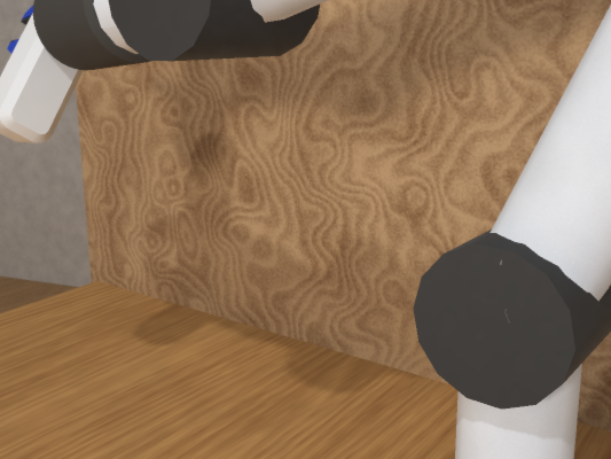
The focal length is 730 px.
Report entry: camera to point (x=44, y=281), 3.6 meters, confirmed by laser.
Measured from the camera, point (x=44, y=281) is 3.6 meters away.
